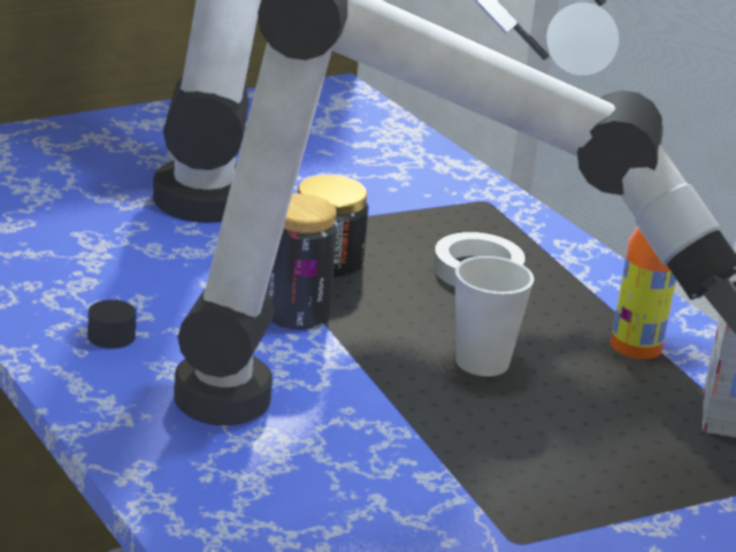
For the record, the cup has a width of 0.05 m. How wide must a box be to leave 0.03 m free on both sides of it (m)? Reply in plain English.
That comes to 0.11 m.
